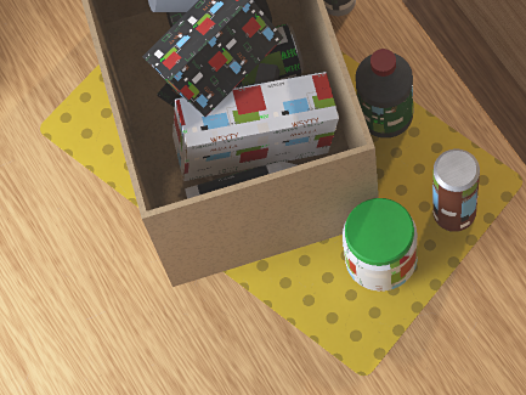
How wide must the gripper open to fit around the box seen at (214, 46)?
0.4 ft.
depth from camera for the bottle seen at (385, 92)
5.9 ft.
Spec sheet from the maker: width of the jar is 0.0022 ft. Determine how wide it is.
It looks closer to 0.3 ft, so I'd double-check that 0.0022 ft.
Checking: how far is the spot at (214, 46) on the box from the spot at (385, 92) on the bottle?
0.7 ft.
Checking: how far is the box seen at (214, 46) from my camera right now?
5.5 ft.
